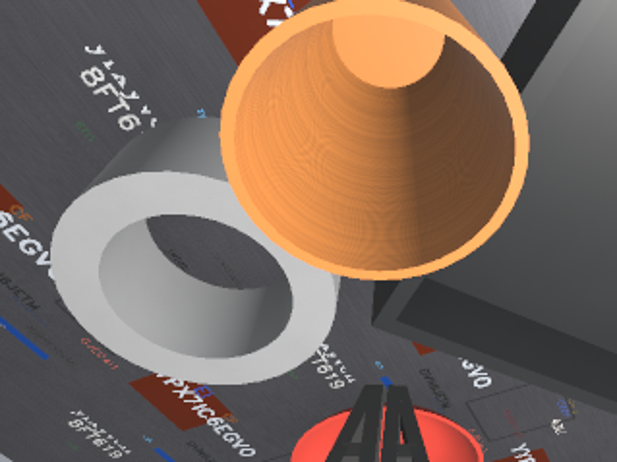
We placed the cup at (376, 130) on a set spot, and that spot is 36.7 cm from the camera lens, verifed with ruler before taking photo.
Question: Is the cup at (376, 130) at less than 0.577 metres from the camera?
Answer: yep

